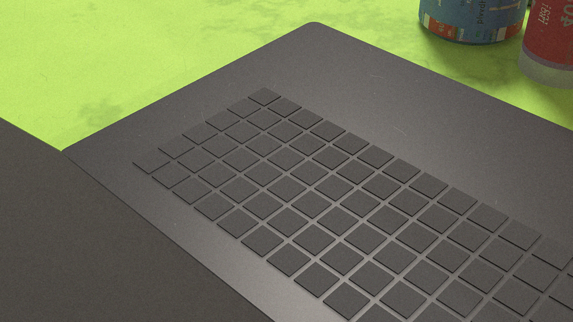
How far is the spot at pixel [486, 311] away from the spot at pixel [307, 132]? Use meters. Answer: ~0.162 m
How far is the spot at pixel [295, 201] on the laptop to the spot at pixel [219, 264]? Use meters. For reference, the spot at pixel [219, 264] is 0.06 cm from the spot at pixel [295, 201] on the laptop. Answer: It looks closer to 0.06 m, so I'd double-check that 0.06 cm.
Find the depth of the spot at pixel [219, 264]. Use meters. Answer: ~0.334 m
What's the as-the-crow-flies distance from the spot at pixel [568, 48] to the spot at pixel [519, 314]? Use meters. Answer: ~0.225 m
